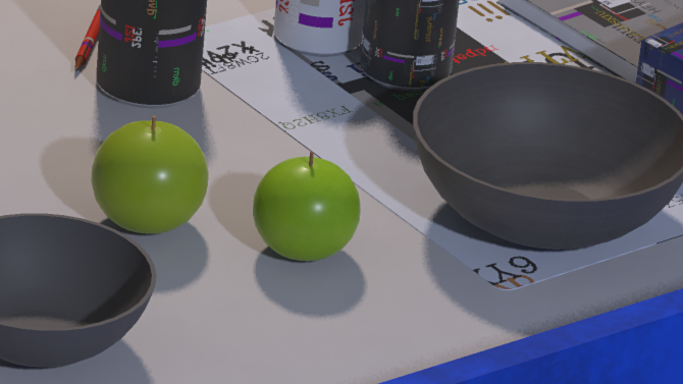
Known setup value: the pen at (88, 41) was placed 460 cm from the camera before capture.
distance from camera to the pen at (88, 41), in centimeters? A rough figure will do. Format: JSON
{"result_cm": 460}
